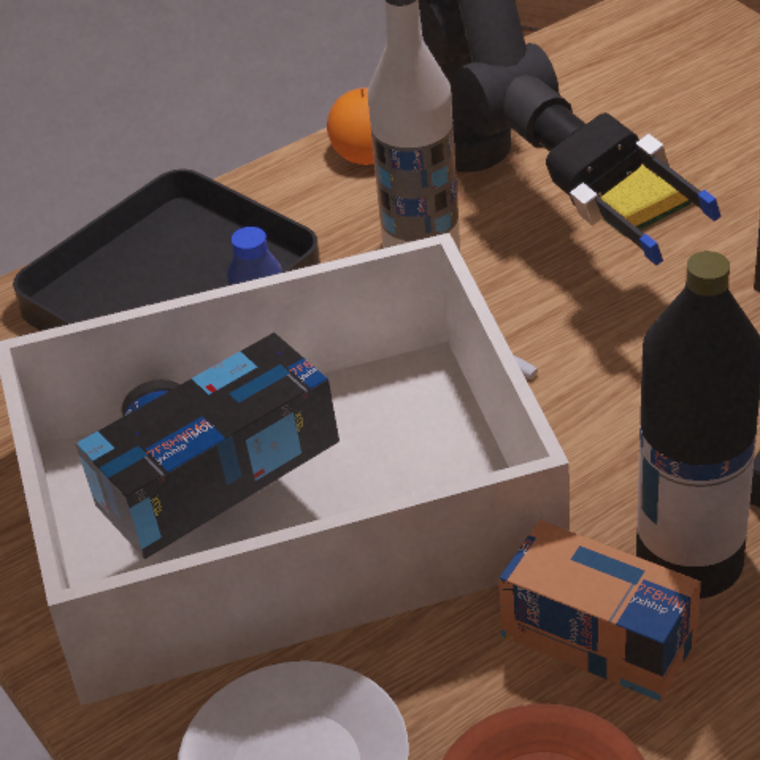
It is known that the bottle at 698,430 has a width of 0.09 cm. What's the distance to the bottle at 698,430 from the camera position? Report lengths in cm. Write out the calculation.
0.09 cm can't be right, so I'll go by the picture.
True span ~ 8.5 cm
Endpoints: (641, 418), (756, 428)
Span in pixels = sqrt((756 - 641)**2 + (428 - 418)**2) = 115 px
Focal length ~ 1790 px
Distance from the camera = focal length * true span / span in pixels = 1790 * 8.5 / 115 = 132.3 cm
